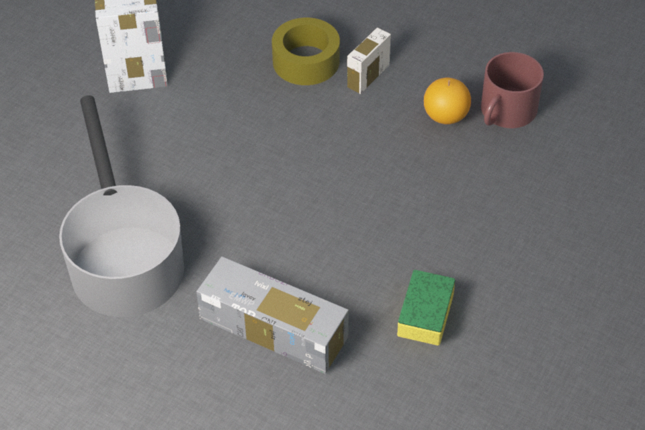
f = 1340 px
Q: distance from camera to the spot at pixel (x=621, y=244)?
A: Its depth is about 1.99 meters.
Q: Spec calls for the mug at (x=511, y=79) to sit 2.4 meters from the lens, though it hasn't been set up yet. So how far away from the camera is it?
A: It's 2.18 meters away.
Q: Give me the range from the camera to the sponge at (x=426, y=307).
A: 1.87 meters from the camera.
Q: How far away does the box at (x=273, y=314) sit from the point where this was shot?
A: About 1.83 meters.
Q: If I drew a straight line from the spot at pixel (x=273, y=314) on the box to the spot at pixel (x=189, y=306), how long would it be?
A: 0.16 meters
